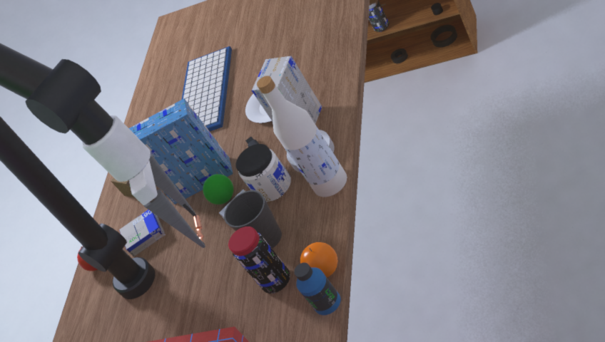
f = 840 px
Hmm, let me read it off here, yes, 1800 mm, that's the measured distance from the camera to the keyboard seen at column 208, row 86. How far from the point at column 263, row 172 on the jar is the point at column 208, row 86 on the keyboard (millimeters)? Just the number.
416
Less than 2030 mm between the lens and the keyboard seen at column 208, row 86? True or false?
True
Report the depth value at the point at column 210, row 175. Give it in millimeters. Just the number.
1588
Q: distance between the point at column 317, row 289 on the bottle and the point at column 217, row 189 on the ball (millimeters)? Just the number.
354
